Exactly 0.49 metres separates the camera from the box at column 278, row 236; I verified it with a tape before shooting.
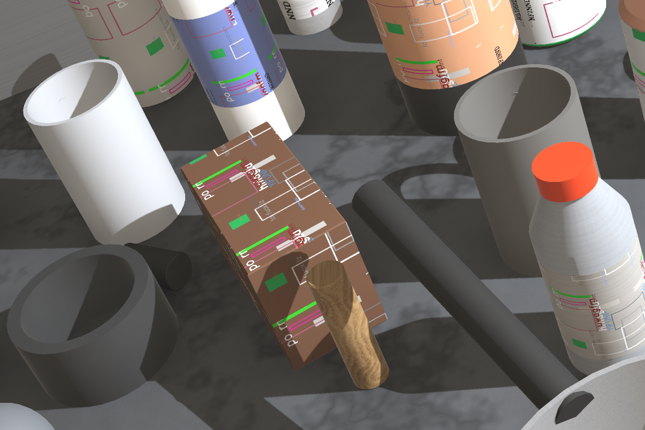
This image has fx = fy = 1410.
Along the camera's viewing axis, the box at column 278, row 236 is 0.49 metres out.
